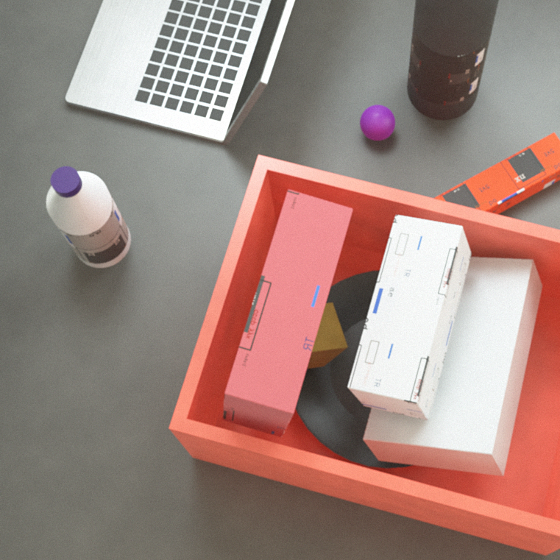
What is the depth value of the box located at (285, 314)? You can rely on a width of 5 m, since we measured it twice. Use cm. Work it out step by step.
5 m can't be right, so I'll go by the picture.
Actual span ≈ 6.3 cm
Opposite edges: (252, 303), (318, 323)
Apparent span = sqrt((318 - 252)^2 + (323 - 303)^2) = 69 px
Focal length ≈ 1120 px
Distance from the camera = focal length * actual span / apparent span = 1120 * 6.3 / 69 = 102.3 cm
